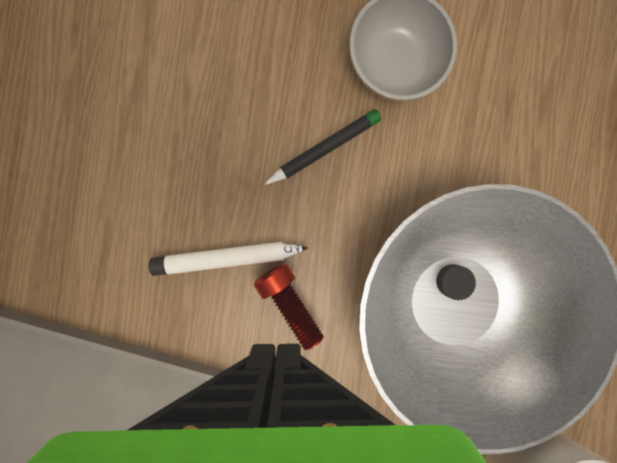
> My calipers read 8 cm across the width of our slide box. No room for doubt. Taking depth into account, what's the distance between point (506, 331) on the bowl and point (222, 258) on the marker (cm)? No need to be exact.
24 cm
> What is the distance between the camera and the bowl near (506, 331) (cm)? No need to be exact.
32 cm
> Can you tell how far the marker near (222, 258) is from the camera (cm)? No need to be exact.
29 cm
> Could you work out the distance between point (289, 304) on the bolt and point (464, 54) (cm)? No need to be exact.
25 cm
